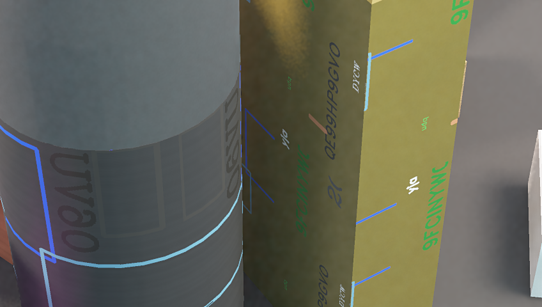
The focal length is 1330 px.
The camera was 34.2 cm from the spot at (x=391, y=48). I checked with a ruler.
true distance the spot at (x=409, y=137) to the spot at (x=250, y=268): 11.4 cm
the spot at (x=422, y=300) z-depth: 42.9 cm
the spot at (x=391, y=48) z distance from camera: 34.2 cm
